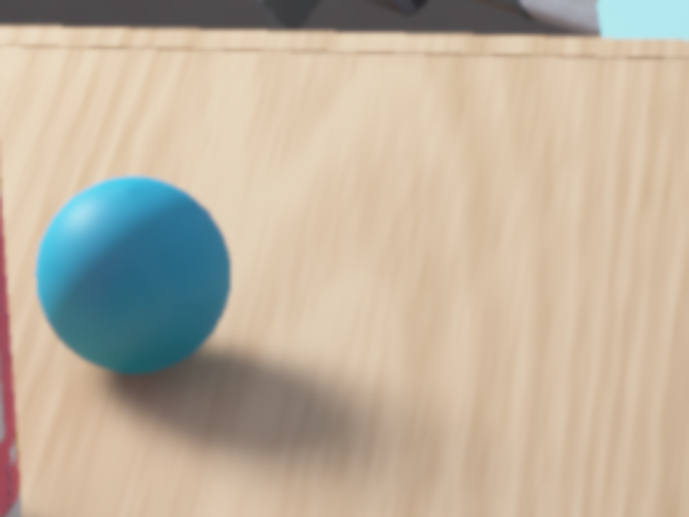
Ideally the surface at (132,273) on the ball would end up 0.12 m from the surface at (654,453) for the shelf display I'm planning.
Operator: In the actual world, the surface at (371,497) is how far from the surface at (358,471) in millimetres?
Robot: 10 mm
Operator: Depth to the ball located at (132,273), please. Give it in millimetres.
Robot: 1024 mm
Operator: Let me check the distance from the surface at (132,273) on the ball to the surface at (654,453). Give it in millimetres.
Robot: 109 mm
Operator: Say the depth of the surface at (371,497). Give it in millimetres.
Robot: 1001 mm
